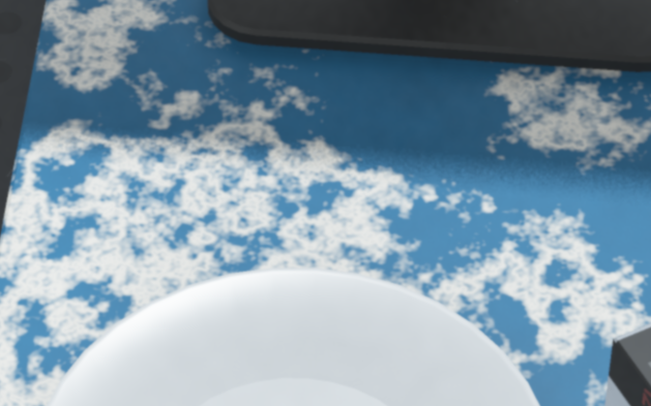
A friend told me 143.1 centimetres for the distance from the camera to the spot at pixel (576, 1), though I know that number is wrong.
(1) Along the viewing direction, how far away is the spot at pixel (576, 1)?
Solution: About 121.6 centimetres from the camera.
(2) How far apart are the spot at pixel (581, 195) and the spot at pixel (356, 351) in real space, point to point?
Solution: ~13.2 centimetres
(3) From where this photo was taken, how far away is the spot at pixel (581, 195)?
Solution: 115.4 centimetres from the camera.
